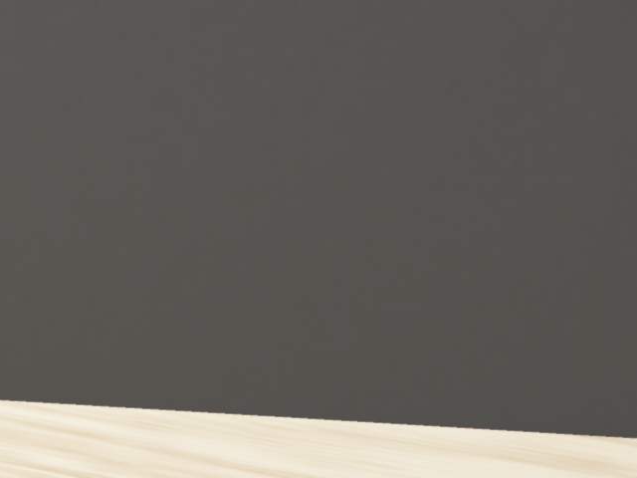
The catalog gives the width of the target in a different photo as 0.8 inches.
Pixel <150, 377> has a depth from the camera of 27.1 inches.
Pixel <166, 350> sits 26.8 inches from the camera.
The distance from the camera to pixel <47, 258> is 26.5 inches.
